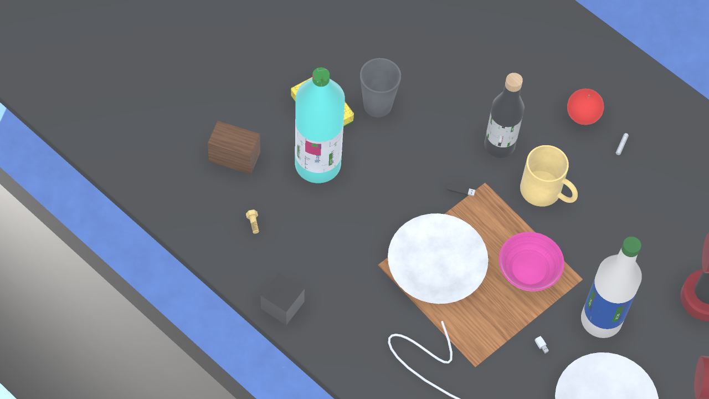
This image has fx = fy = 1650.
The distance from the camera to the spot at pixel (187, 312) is 12.9 feet.
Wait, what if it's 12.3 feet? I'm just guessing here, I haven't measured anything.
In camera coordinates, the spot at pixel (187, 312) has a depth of 12.9 feet.
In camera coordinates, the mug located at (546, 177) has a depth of 10.3 feet.
